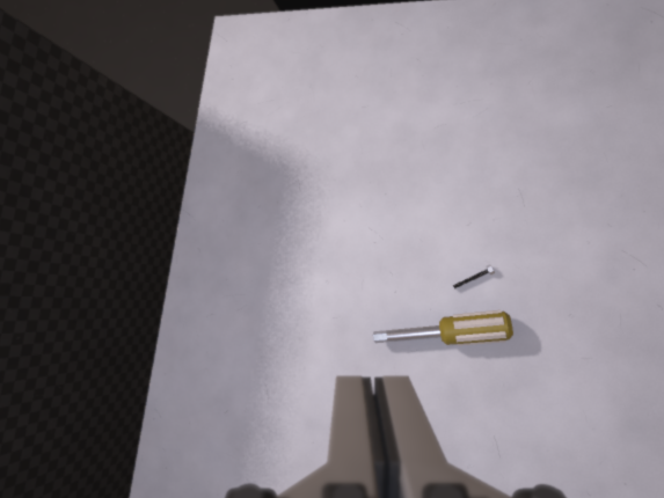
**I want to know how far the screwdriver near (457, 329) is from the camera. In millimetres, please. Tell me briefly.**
Roughly 298 mm from the viewpoint.

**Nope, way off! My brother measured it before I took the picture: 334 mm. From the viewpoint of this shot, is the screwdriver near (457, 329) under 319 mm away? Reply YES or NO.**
NO.

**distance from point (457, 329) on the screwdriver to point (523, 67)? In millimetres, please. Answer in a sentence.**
It comes to 222 mm.

